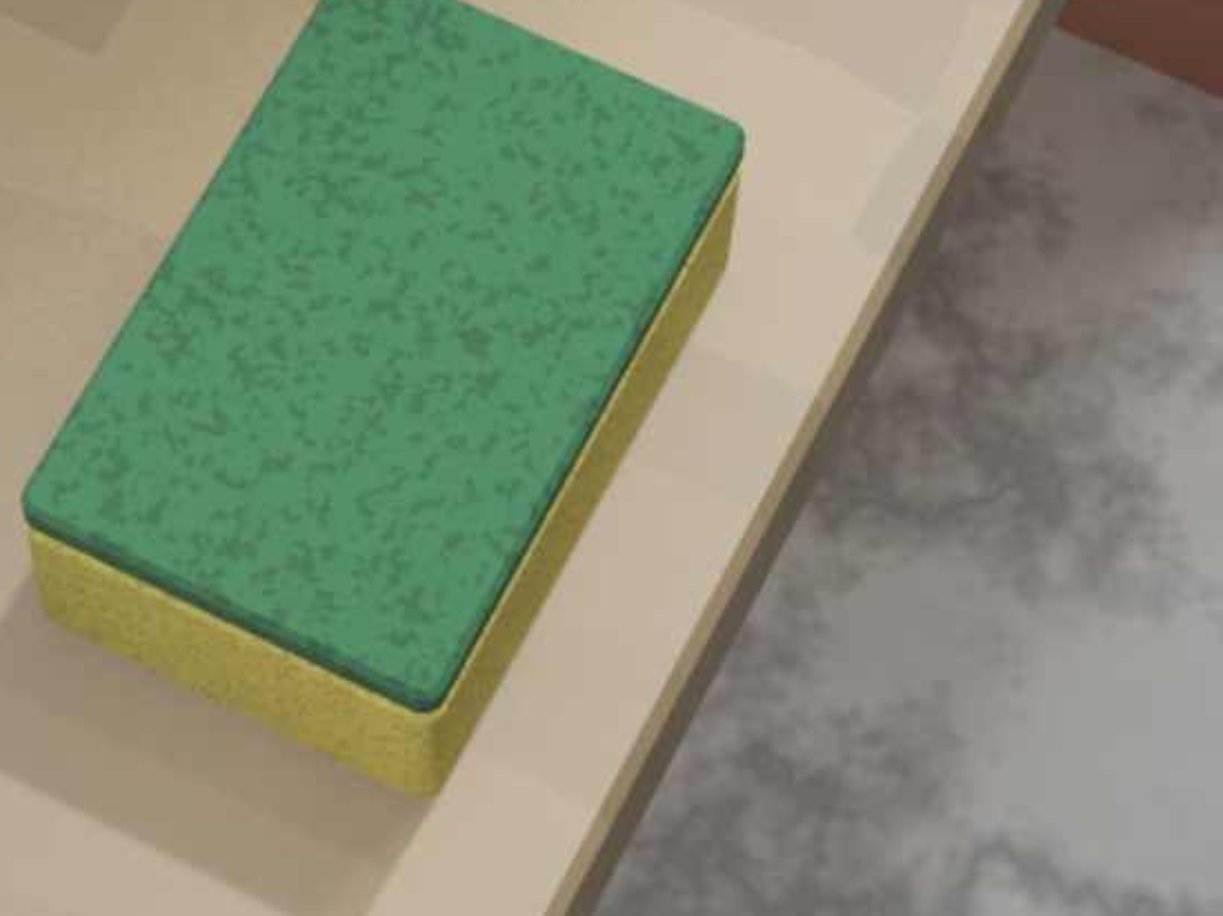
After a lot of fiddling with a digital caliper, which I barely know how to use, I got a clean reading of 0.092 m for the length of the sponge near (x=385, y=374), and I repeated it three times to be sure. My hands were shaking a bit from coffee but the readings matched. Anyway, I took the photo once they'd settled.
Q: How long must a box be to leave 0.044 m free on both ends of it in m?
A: 0.18
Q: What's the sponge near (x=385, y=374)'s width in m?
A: 0.063
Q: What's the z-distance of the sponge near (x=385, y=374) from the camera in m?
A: 0.521
